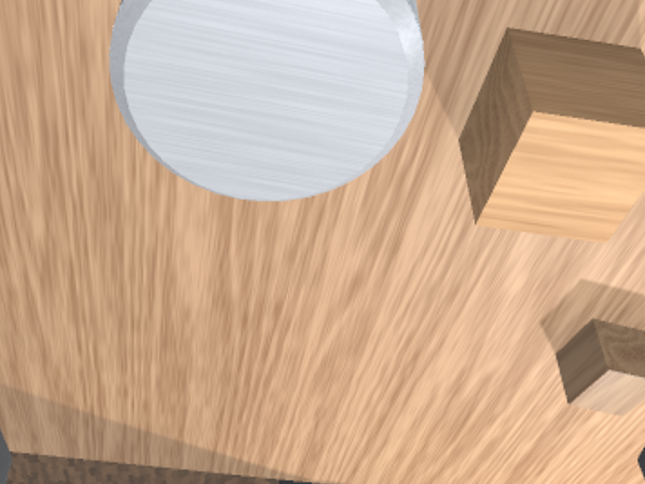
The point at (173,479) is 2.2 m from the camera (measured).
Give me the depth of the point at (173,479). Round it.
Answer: No need to estimate: it's 2.2 m.
